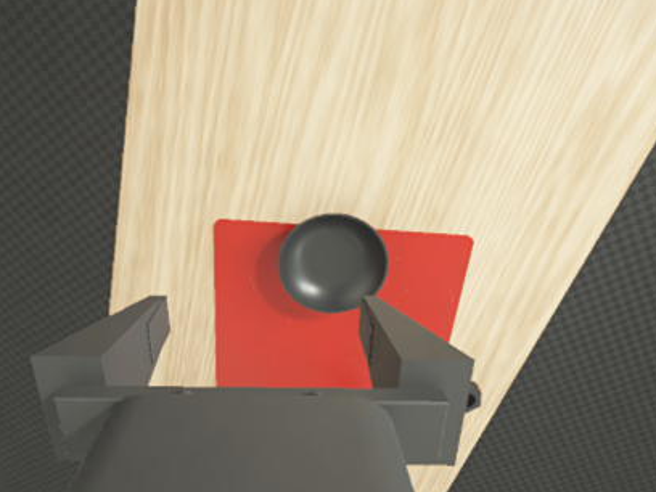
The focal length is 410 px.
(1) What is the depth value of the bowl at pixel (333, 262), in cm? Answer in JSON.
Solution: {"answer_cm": 48.7}
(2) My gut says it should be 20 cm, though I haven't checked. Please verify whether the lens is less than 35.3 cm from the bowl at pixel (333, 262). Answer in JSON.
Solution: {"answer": false}
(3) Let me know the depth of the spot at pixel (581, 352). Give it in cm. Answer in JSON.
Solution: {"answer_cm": 153.2}
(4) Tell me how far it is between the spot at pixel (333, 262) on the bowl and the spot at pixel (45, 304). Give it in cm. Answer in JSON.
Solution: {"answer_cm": 137.1}
